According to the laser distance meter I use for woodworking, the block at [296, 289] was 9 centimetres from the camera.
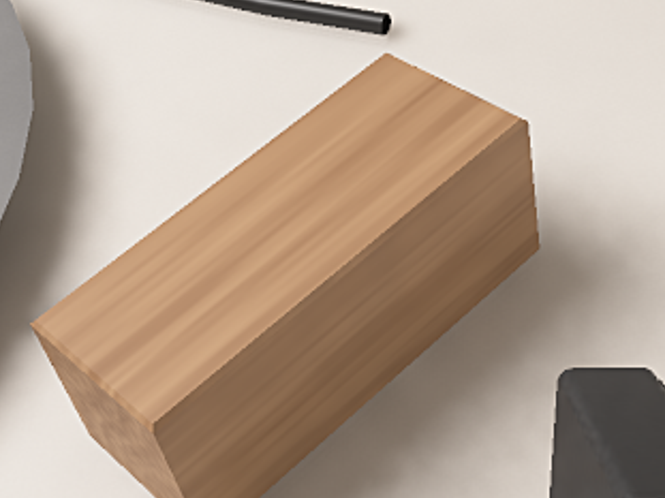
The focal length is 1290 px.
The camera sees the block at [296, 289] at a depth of 9 centimetres.
